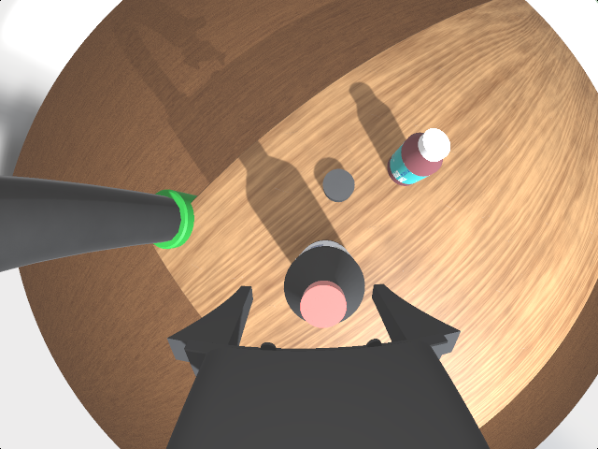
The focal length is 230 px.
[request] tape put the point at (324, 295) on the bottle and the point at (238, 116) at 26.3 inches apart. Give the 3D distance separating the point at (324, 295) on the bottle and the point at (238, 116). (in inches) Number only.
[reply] 26.3
